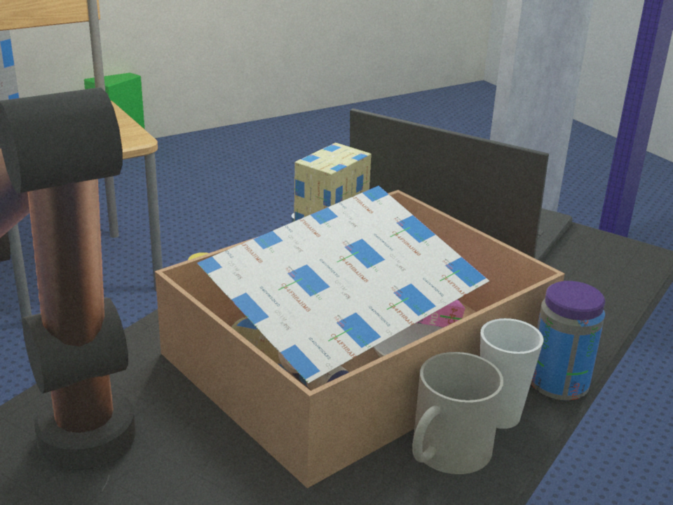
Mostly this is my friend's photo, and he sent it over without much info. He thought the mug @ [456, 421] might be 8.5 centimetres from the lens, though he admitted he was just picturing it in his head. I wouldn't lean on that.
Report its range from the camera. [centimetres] Maybe 91.1 centimetres.
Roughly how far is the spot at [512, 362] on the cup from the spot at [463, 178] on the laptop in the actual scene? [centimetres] I'd say 41.3 centimetres.
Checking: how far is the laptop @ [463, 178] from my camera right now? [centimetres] The laptop @ [463, 178] sits about 130.3 centimetres away.
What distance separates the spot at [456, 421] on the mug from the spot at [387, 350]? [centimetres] The distance is about 22.9 centimetres.
